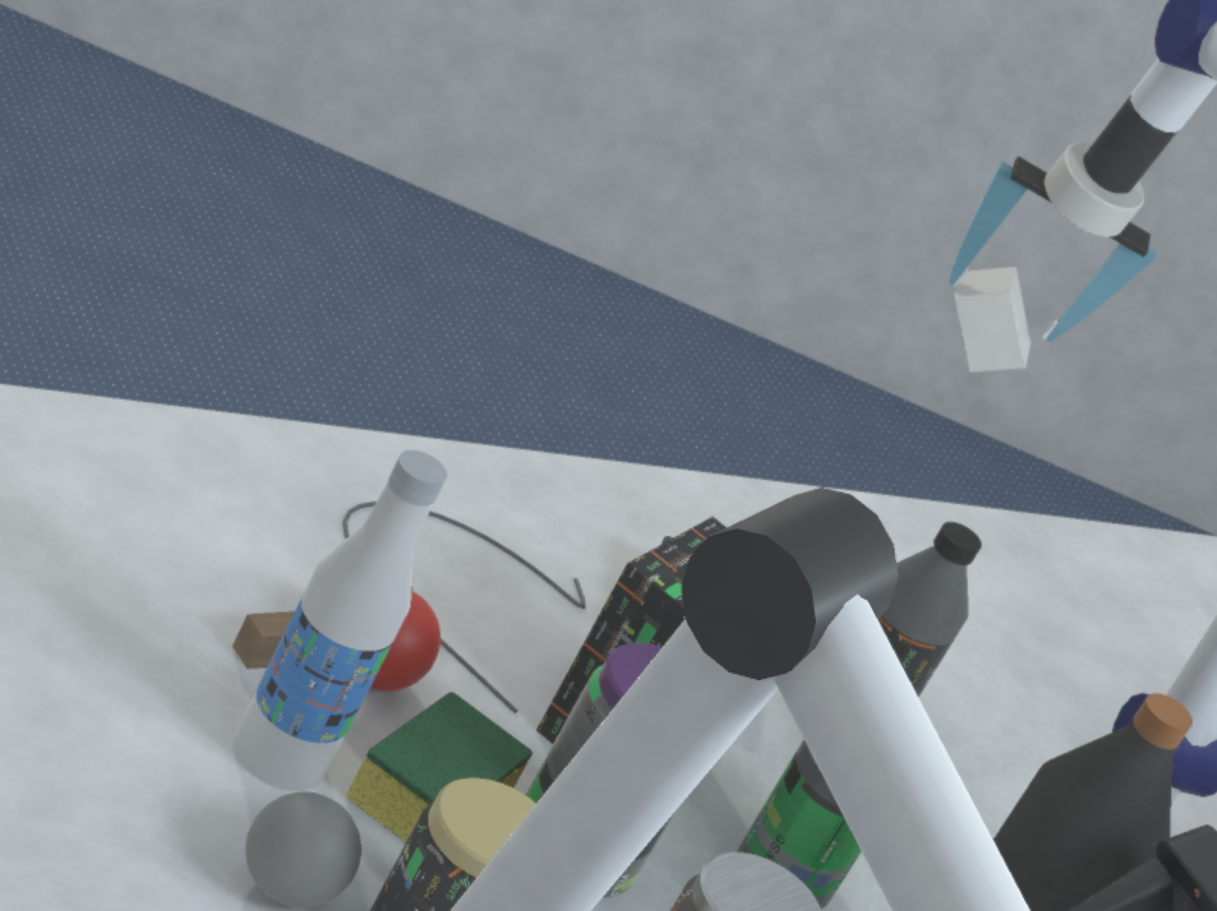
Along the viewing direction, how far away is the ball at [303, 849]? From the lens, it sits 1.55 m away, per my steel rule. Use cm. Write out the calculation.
Depth ≈ 155.0 cm (from the question)
No estimate is needed, so the answer is 155.0 cm.
